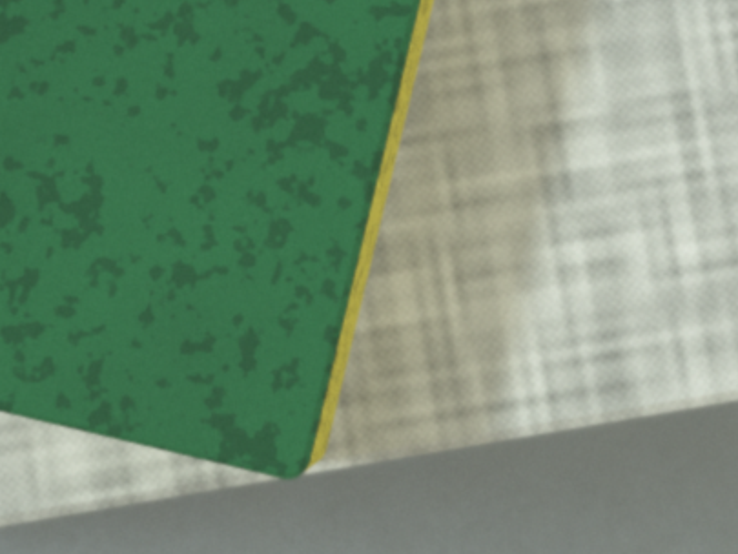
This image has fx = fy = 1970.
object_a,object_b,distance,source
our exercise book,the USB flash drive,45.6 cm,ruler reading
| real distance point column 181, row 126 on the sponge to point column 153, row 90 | 0.8 cm |
